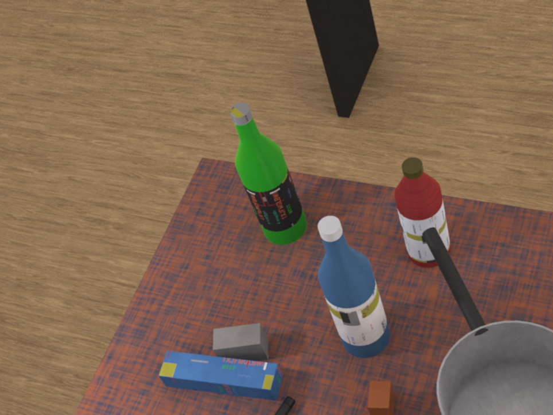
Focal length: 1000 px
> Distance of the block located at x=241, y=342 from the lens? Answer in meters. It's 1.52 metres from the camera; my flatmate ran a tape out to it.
1.52 metres
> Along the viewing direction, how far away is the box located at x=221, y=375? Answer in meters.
around 1.51 metres
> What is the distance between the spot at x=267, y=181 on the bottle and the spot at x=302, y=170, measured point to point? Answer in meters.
around 1.39 metres
